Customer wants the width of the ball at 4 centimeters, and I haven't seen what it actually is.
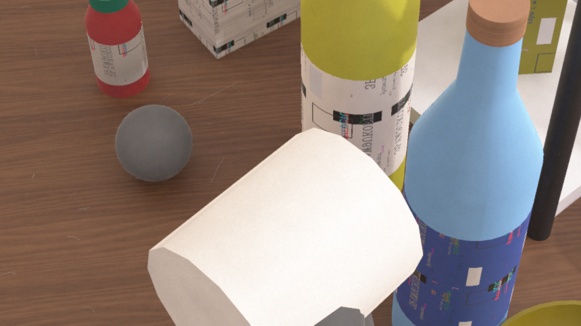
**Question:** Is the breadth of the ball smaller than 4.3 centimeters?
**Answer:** No

